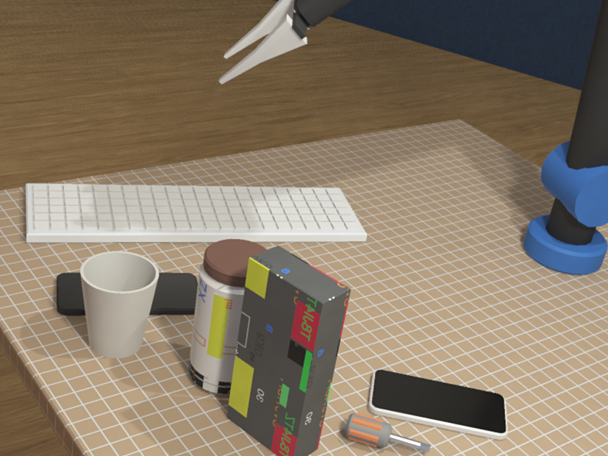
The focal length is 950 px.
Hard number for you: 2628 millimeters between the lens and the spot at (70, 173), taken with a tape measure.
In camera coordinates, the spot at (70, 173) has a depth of 2628 millimeters.
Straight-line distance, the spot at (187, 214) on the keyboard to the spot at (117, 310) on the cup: 307 millimeters.
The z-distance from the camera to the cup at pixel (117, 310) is 943 millimeters.
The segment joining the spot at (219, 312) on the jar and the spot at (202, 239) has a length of 312 millimeters.
